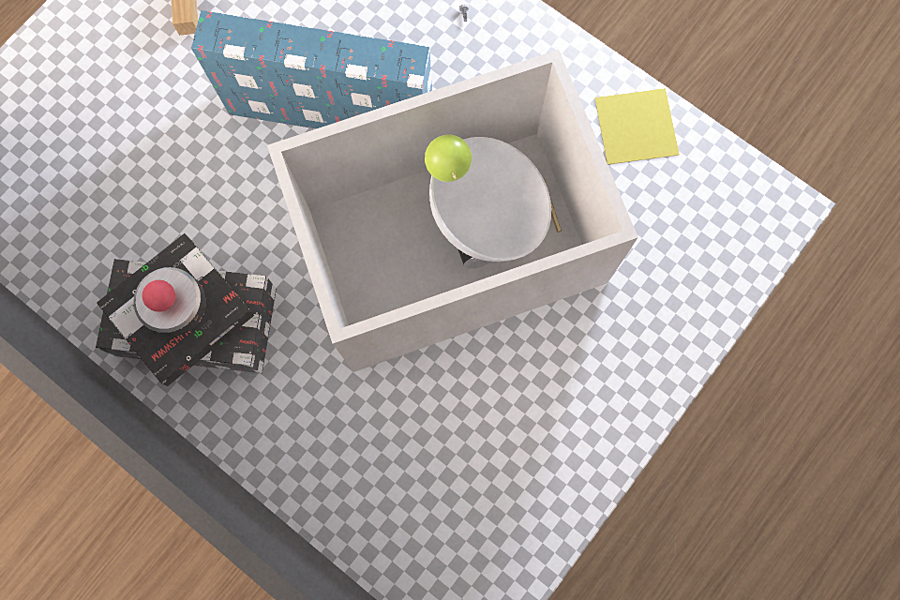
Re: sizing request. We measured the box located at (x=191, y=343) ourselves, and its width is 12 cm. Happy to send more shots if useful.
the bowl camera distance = 102.9 cm
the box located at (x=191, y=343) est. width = 12 cm
